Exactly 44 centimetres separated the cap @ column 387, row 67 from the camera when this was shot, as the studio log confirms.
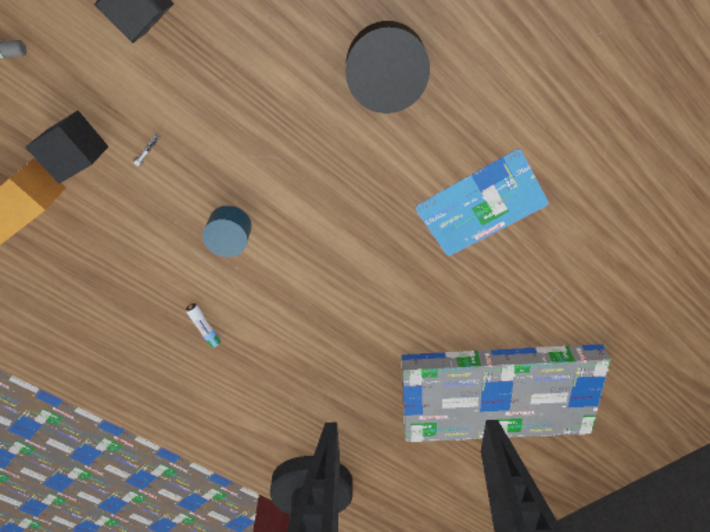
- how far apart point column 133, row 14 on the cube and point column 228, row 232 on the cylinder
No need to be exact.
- about 20 centimetres
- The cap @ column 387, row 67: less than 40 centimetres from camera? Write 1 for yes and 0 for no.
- 0
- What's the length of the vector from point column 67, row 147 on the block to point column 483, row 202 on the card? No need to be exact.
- about 37 centimetres
